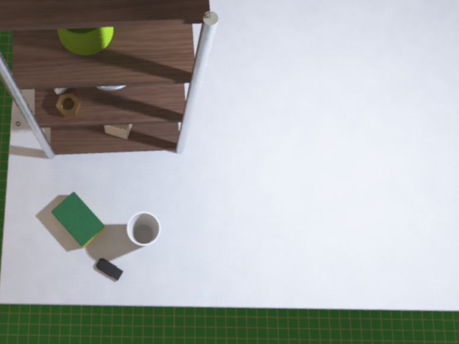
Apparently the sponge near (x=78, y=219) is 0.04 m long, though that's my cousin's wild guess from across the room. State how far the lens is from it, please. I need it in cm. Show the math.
True size ~ 10.2 cm
Opposite edges: (62, 201), (94, 237)
Size in the image = sqrt((94 - 62)**2 + (237 - 201)**2) = 48 px
Focal length ~ 670 px
Distance = focal length * true size / size in the image = 670 * 10.2 / 48 = 142.4 cm
